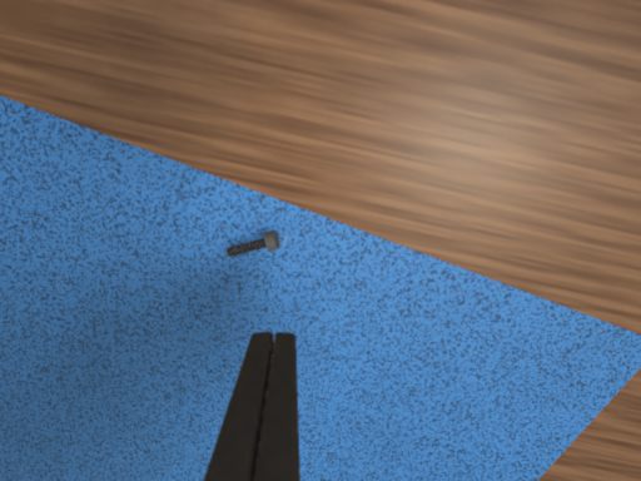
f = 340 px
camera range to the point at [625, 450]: 0.165 m
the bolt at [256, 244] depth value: 0.132 m
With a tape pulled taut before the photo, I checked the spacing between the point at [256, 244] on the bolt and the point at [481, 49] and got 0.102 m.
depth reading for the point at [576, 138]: 0.117 m
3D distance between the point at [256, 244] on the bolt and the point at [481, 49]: 0.102 m
